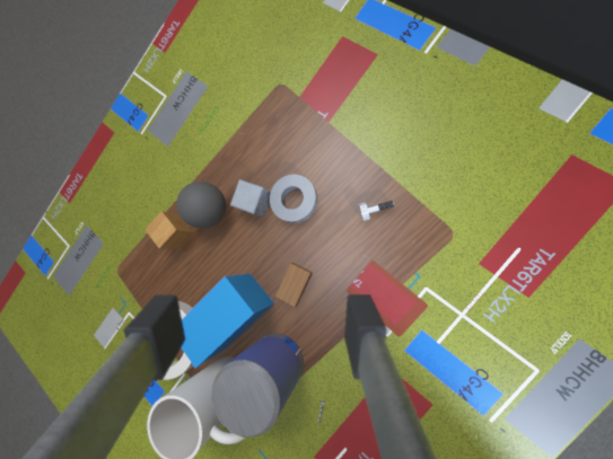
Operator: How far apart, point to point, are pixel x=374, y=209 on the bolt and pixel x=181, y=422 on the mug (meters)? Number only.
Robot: 0.349
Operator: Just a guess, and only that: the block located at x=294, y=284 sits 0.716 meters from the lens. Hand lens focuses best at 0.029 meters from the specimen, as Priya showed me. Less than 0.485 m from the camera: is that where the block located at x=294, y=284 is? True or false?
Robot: True
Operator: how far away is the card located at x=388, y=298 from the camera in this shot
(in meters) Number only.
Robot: 0.334
